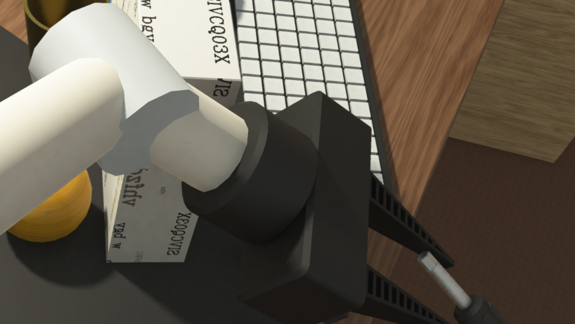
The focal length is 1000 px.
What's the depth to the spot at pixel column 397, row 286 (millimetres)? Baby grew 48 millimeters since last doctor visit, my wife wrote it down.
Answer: 589 millimeters
